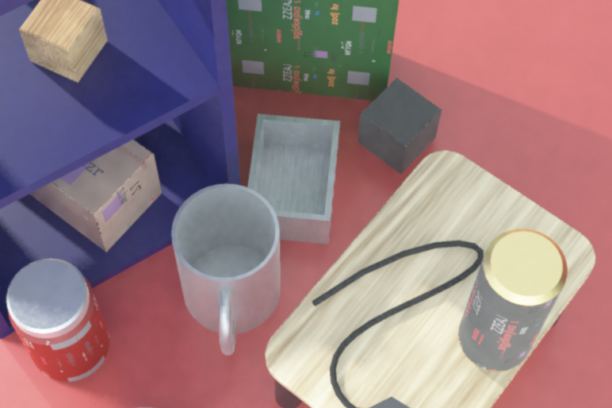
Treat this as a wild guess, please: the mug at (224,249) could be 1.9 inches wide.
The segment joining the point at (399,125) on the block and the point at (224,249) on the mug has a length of 7.3 inches.
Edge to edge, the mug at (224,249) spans 3.1 inches.
